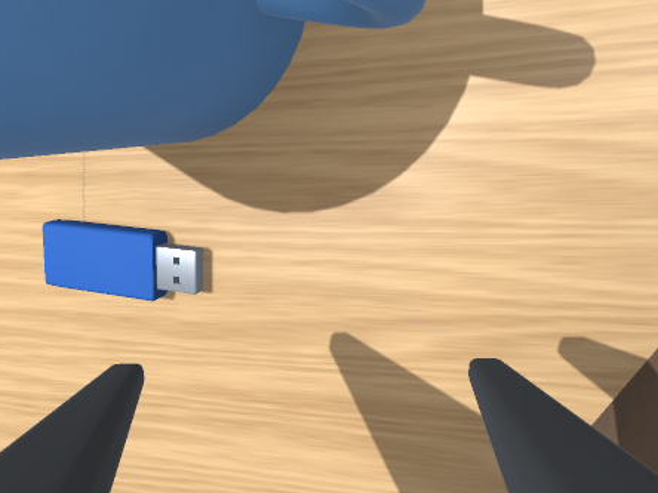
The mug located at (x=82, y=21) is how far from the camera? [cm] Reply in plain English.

That's 8.3 cm.

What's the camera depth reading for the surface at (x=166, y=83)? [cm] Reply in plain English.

I'd estimate 11.2 cm.

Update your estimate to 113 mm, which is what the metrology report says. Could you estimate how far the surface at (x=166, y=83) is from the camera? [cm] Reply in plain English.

It's 11.3 cm, as stated.

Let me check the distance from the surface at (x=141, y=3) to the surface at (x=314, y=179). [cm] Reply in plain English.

It comes to 7.5 cm.

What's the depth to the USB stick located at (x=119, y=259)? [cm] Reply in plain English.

The depth is 17.3 cm.

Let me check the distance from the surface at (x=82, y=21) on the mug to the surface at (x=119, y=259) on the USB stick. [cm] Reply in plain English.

9.9 cm

